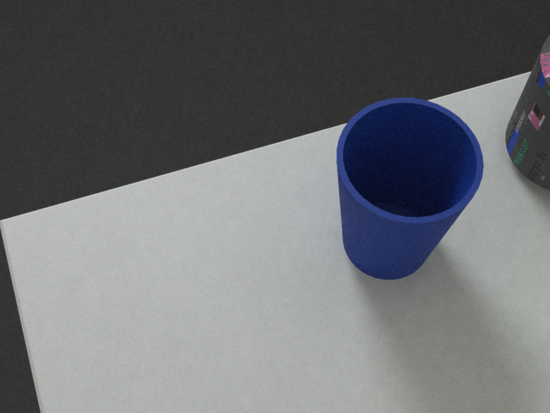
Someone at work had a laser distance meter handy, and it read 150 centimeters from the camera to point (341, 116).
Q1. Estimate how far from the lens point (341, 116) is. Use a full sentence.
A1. Along the camera's viewing axis, point (341, 116) is 150 centimeters out.

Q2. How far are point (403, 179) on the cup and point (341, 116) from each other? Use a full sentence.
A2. The direct distance between point (403, 179) on the cup and point (341, 116) works out to 101 centimeters.

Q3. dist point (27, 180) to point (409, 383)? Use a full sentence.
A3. The direct distance between point (27, 180) and point (409, 383) works out to 108 centimeters.

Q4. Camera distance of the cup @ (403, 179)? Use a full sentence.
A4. The range from the camera to the cup @ (403, 179) is 50 centimeters.

